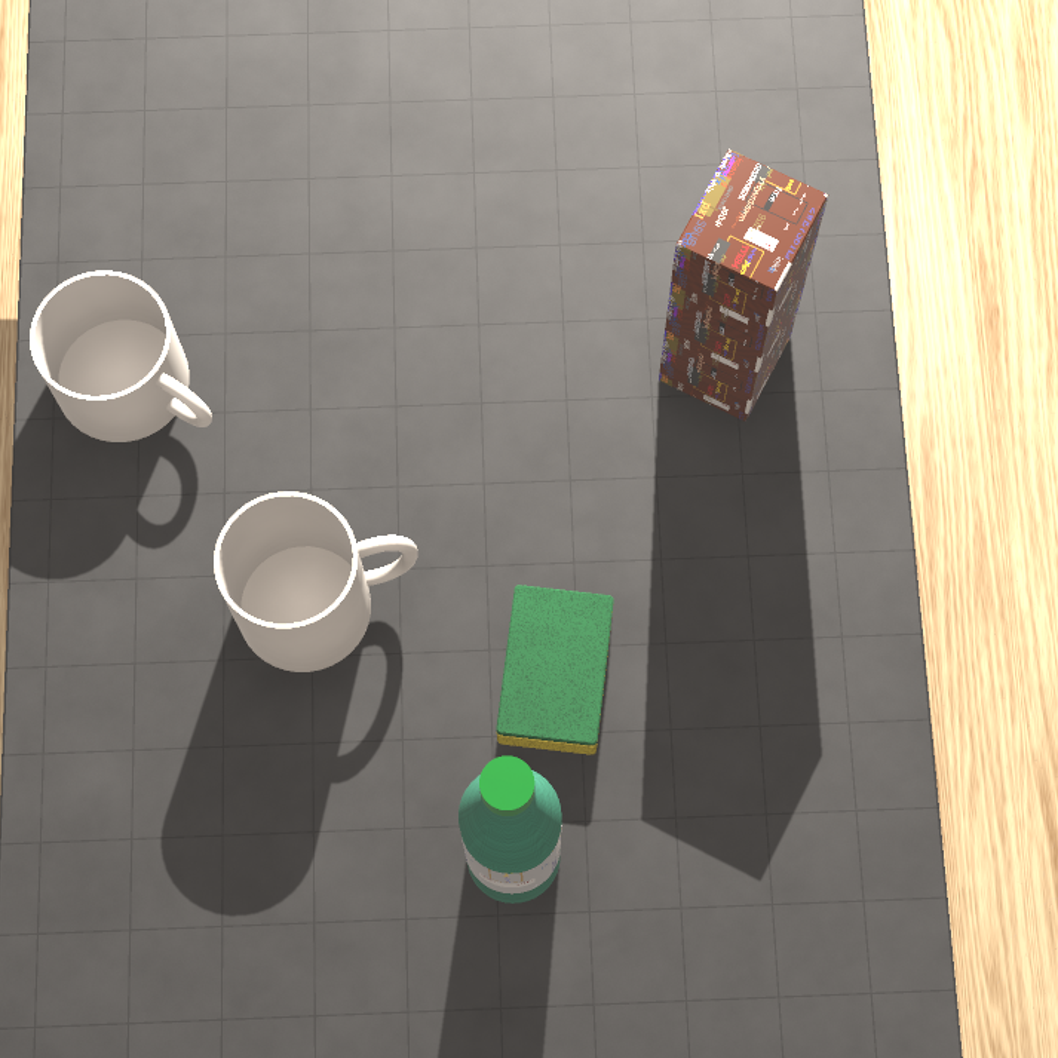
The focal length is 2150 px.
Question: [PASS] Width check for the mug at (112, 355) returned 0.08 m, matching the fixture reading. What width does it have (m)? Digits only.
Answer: 0.08

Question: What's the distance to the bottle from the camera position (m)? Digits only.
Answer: 1.04

